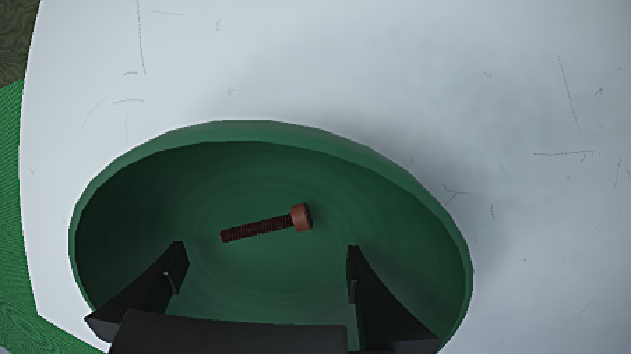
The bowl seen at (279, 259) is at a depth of 0.15 metres.
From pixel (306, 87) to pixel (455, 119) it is 0.06 metres.
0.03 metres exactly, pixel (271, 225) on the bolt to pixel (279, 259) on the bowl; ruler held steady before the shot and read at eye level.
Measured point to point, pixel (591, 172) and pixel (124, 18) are 0.24 metres apart.
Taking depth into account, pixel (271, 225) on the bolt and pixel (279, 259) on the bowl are 0.03 metres apart.
